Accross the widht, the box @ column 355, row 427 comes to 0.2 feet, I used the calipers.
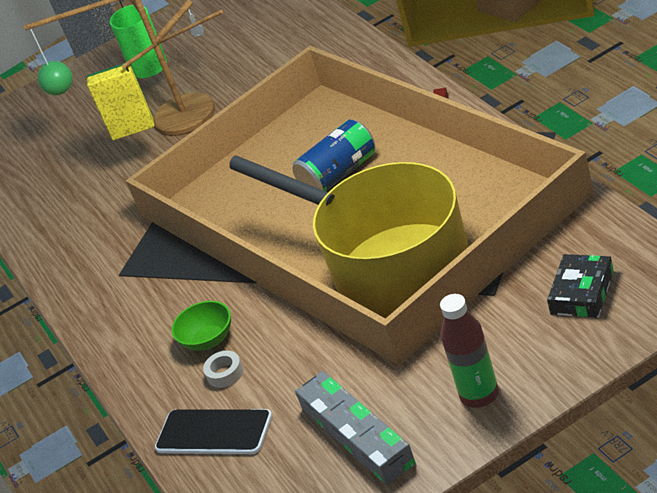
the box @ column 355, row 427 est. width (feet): 0.2
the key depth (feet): 9
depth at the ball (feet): 8.8
